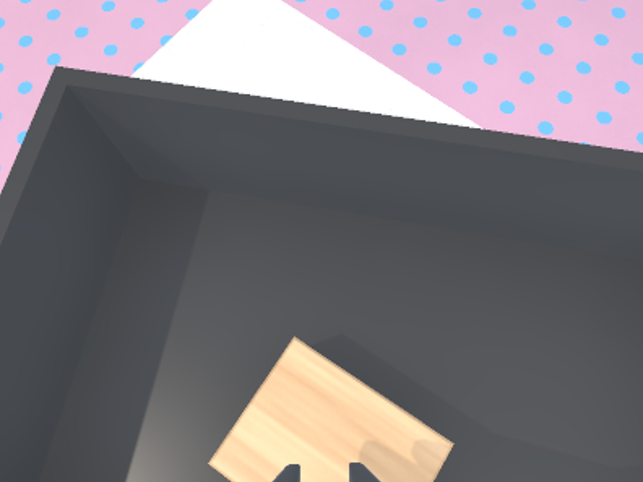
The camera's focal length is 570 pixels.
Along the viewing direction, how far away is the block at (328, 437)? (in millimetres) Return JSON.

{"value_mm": 144}

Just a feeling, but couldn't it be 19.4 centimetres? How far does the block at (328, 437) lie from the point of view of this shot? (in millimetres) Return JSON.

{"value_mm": 144}

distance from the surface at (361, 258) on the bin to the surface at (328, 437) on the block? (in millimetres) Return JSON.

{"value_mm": 59}

